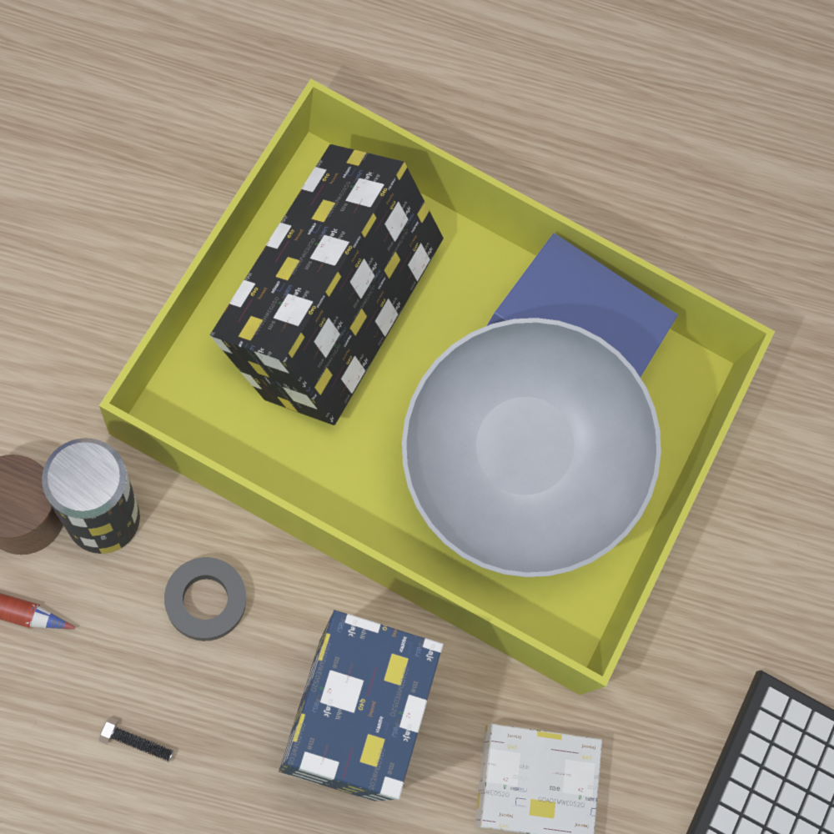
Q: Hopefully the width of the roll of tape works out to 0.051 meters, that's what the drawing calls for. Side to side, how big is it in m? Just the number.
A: 0.057
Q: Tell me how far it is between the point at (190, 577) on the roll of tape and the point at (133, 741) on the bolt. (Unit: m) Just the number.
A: 0.119
